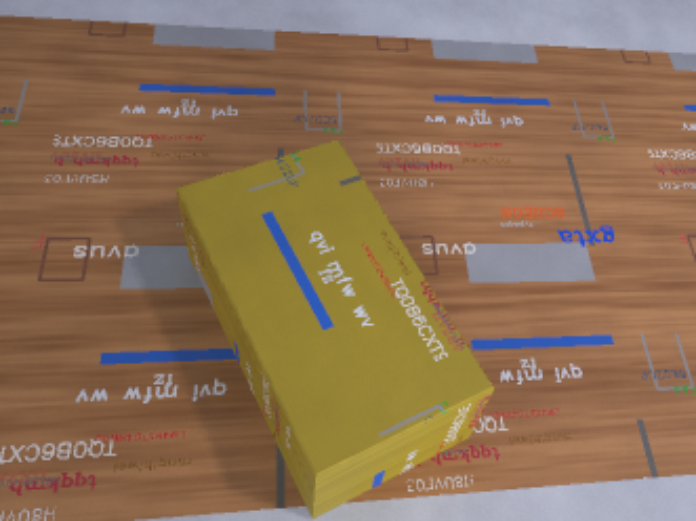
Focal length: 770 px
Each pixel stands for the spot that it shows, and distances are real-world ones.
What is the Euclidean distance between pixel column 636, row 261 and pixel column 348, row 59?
Approx. 203 millimeters.
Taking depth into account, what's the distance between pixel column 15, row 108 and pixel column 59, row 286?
Approx. 112 millimeters.
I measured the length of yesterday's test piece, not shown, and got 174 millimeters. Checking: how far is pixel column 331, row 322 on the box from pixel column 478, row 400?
Approx. 63 millimeters.
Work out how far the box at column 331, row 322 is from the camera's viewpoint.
Approx. 295 millimeters.
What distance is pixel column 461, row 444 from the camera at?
Approx. 326 millimeters.
